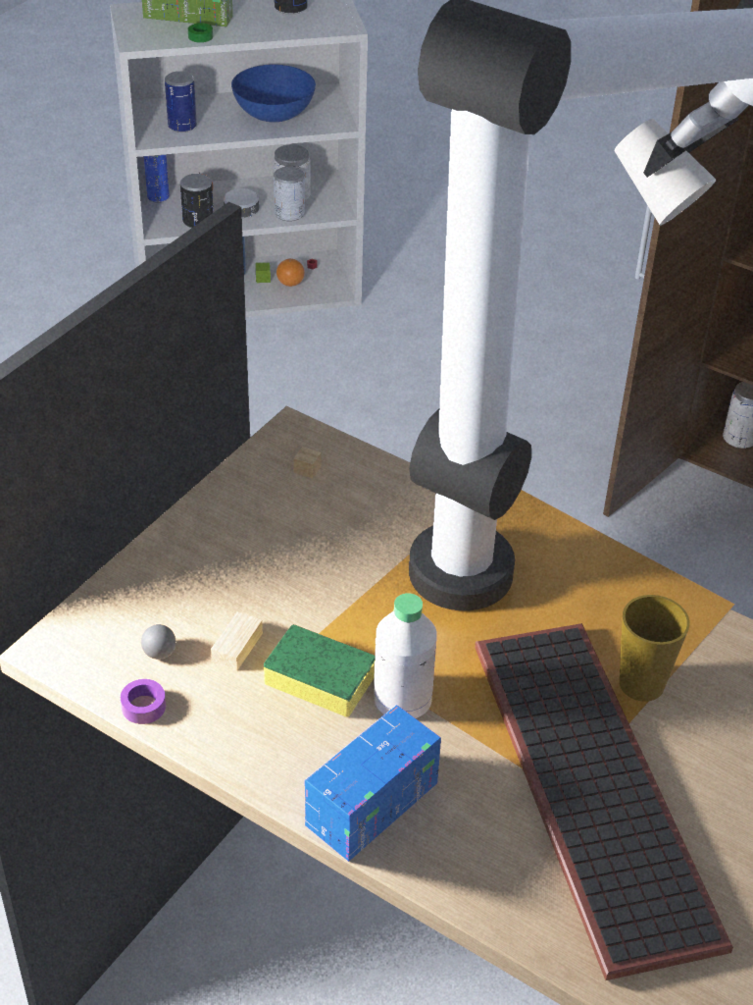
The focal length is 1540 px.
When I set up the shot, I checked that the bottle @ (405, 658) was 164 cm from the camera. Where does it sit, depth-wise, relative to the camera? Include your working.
Depth ≈ 164.0 cm (as stated)
No estimate is needed, so the answer is 164.0 cm.
